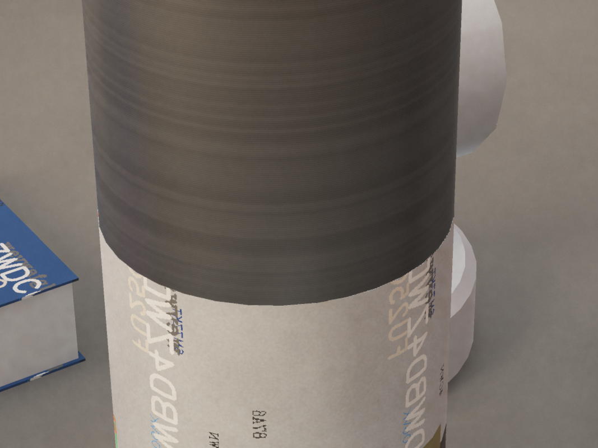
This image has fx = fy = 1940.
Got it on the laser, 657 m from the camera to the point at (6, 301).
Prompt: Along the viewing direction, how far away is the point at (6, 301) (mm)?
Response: About 657 millimeters, going by the photo. Is 657 m a typo?

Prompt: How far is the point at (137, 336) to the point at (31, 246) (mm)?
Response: approx 228 millimeters

